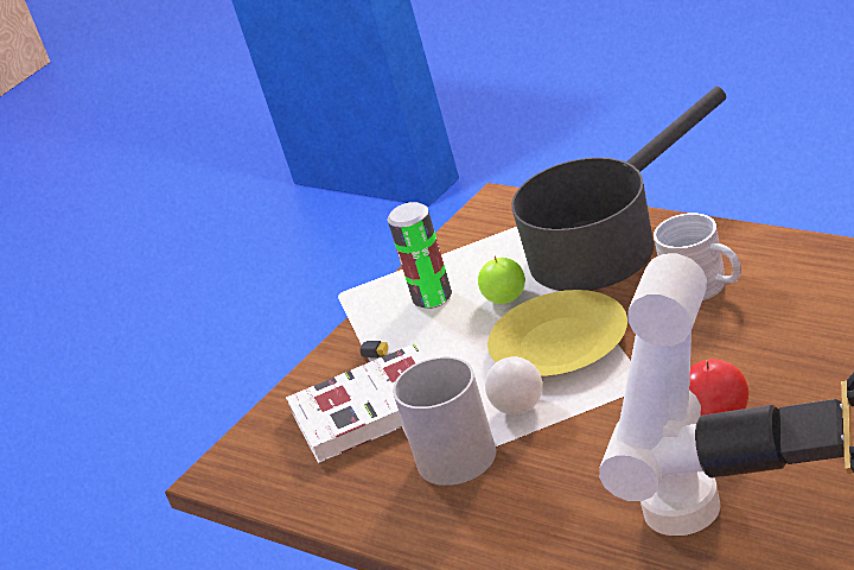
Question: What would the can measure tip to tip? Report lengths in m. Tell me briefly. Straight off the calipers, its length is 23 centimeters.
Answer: 0.23 m.

